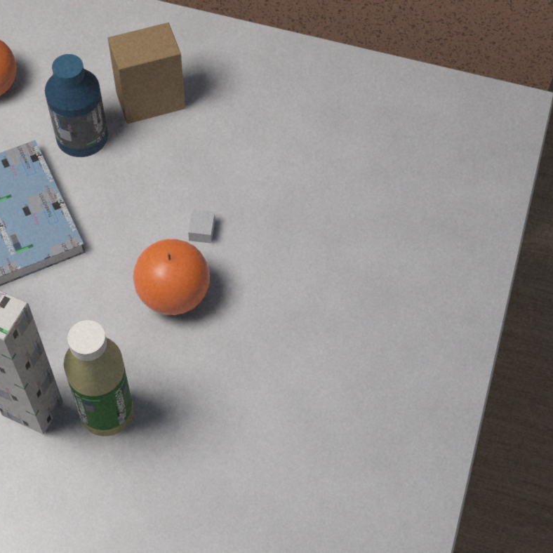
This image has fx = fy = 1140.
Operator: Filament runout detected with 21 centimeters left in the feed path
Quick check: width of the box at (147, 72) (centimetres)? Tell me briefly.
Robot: Close to 6.9 centimeters.
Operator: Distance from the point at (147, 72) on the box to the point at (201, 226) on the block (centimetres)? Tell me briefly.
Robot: They're about 16.6 centimeters apart.
